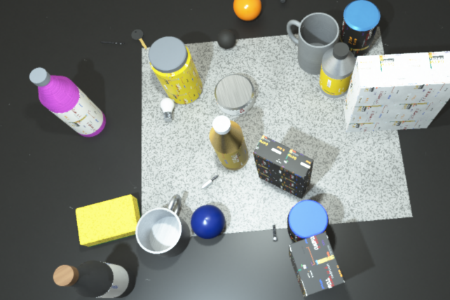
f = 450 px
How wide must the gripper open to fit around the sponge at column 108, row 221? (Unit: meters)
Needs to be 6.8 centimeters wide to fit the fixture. Roughly 0.078 m
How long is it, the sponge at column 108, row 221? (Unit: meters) Roughly 0.118 m
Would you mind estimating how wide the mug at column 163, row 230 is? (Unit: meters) Roughly 0.095 m
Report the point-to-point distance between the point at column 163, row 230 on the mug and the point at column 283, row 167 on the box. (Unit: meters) Roughly 0.301 m
